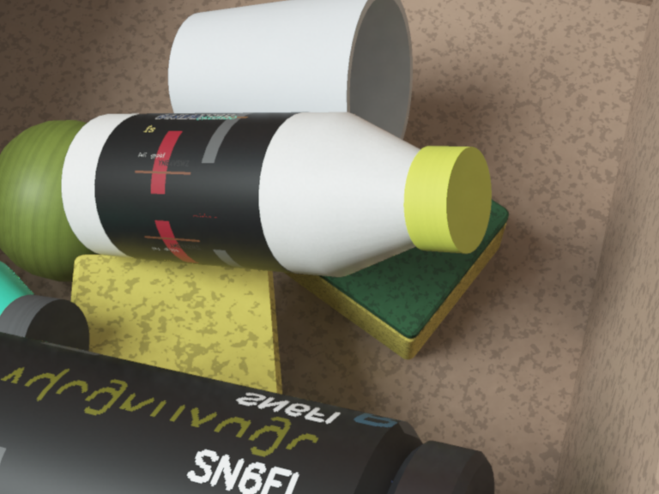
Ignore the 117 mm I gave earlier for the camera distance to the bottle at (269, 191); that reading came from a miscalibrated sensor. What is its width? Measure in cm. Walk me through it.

Distance: about 31.8 cm
Endpoints: (276, 112), (276, 271)
Size in the image = 271 - 112 = 159 px
Focal length: about 1060 px
True size = distance * size in the image / focal length = 31.8 * 159 / 1060 = 4.8 cm
